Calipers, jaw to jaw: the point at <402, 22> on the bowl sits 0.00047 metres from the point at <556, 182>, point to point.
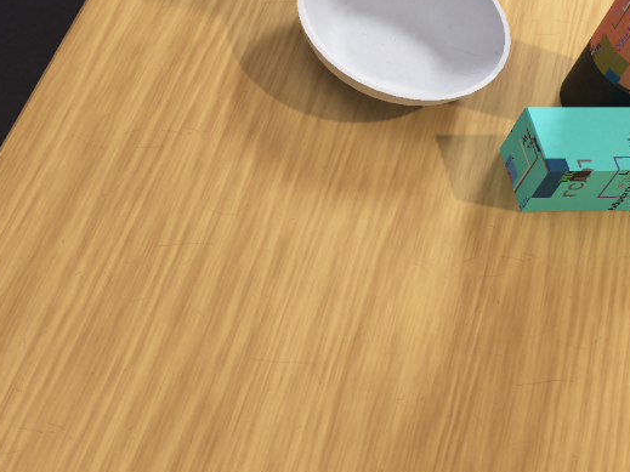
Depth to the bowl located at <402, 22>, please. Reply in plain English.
The depth is 0.702 metres.
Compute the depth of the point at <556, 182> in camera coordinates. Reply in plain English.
About 0.628 metres.
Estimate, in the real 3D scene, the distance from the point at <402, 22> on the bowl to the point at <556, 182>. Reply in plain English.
About 0.142 metres, going by the photo. Is 0.00047 metres a typo?
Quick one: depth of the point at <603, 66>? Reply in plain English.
About 0.66 metres from the camera.
